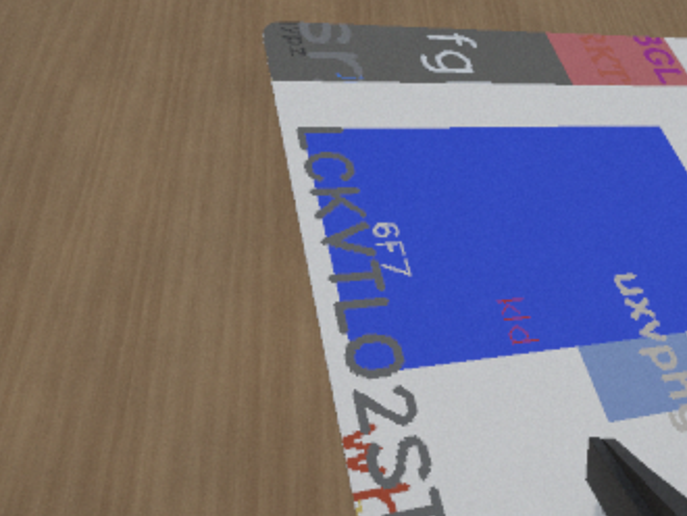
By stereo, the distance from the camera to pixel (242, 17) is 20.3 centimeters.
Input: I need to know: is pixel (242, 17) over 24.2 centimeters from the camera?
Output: No
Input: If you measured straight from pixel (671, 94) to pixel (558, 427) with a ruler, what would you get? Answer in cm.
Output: 14.1
